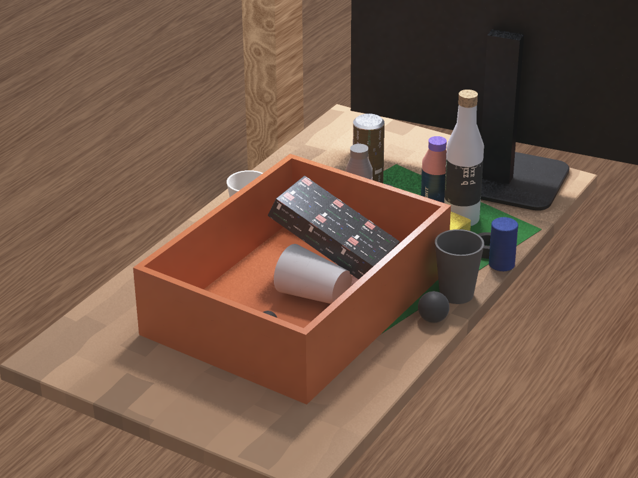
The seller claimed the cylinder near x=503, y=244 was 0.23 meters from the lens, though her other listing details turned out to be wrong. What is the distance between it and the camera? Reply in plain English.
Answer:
The range from the camera to the cylinder near x=503, y=244 is 2.28 meters.
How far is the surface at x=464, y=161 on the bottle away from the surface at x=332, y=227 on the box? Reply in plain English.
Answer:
As the crow flies, the surface at x=464, y=161 on the bottle to the surface at x=332, y=227 on the box is 0.28 meters.
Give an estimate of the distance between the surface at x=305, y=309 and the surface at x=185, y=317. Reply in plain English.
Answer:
A straight line from the surface at x=305, y=309 to the surface at x=185, y=317 would be 0.21 meters long.
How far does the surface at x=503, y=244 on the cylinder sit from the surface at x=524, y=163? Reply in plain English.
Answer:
The straight-line distance between the surface at x=503, y=244 on the cylinder and the surface at x=524, y=163 is 0.34 meters.
